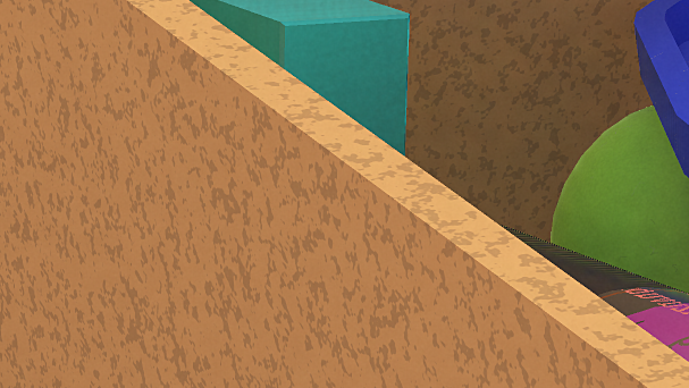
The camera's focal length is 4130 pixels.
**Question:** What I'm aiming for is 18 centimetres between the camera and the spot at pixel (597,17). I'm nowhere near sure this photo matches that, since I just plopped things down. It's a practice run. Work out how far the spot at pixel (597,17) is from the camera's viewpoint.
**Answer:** Around 104.9 centimetres.

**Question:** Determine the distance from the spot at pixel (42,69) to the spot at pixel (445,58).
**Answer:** roughly 24.9 centimetres

